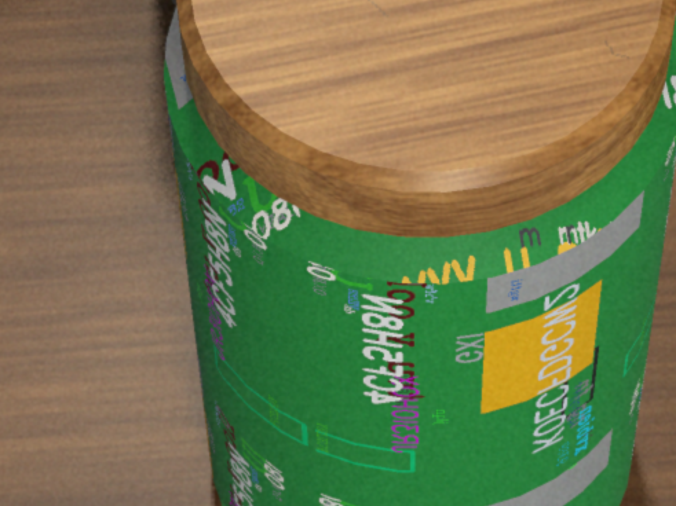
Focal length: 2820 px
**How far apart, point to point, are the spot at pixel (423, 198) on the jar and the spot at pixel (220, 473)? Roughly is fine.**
5 inches

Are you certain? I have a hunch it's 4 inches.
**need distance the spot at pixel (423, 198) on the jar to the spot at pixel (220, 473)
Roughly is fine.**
5 inches

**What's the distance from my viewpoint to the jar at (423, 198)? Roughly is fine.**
15 inches

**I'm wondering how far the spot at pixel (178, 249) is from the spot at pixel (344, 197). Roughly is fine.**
6 inches

